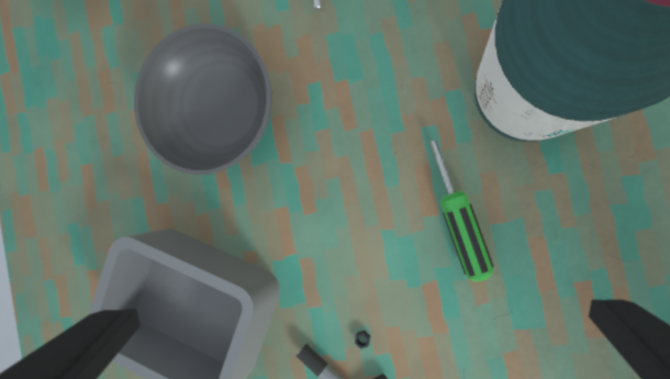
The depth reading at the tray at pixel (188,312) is 0.301m.
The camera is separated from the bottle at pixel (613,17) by 0.089m.
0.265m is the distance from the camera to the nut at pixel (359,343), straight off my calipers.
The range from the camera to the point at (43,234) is 0.339m.
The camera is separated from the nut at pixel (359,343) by 0.265m.
